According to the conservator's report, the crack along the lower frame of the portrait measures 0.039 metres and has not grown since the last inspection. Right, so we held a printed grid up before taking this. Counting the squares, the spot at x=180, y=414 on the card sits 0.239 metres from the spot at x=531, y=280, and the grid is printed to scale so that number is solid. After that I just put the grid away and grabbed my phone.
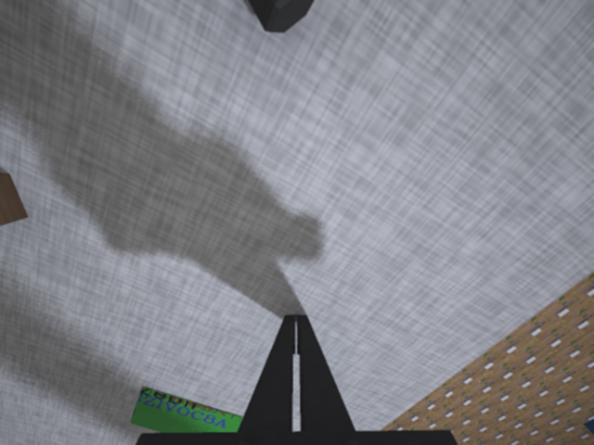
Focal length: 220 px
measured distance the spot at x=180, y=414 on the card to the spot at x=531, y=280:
0.239 metres
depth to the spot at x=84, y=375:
0.148 metres
